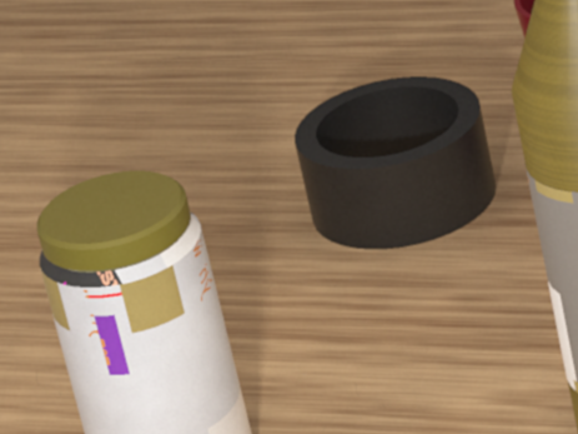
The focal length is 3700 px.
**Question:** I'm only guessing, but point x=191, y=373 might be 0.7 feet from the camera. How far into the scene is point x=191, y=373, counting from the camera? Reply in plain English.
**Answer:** The scene depth at point x=191, y=373 is 5.6 feet.

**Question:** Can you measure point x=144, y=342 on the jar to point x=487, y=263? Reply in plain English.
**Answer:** Going straight from point x=144, y=342 on the jar to point x=487, y=263 covers 0.8 feet.

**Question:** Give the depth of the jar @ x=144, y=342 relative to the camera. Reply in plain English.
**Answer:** The depth of the jar @ x=144, y=342 is 5.5 feet.

